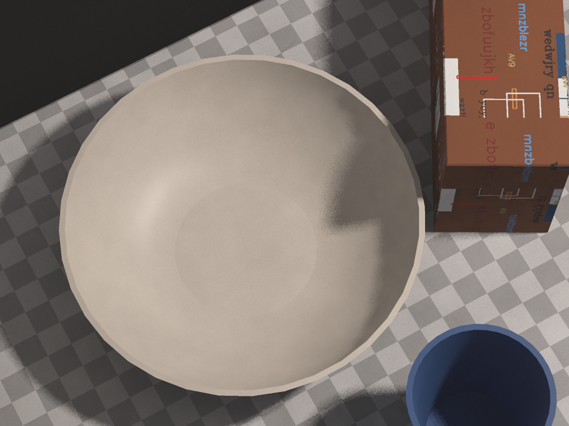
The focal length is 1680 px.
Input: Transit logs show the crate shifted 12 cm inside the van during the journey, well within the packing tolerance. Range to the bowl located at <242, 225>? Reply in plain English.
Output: 90.8 cm from the camera.
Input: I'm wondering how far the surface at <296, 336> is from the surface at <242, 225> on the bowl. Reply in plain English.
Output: Roughly 7.1 cm.
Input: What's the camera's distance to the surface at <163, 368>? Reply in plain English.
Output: The surface at <163, 368> sits about 84.8 cm away.
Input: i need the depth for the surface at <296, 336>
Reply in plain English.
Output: 88 cm.
